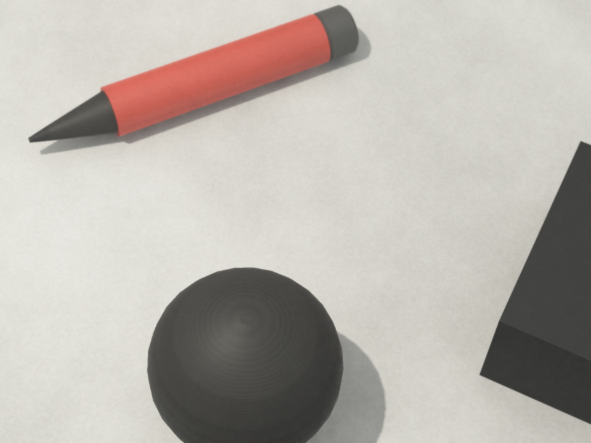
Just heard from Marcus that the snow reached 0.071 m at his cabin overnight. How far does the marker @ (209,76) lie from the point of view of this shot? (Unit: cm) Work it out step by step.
Physical size: about 8.6 cm
Opposite edges: (29, 140), (355, 24)
Size in the image = sqrt((355 - 29)^2 + (140 - 24)^2) = 346 px
Focal length: about 1270 px
Depth = focal length * physical size / size in the image = 1270 * 8.6 / 346 = 31.6 cm
